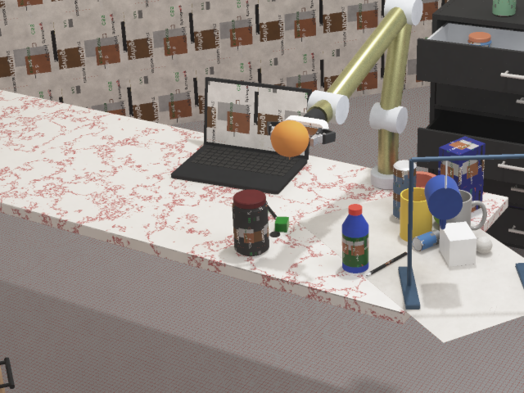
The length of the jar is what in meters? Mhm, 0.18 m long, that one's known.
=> 0.18 m
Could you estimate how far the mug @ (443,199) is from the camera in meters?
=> approximately 2.87 m
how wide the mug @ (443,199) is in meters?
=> approximately 0.09 m
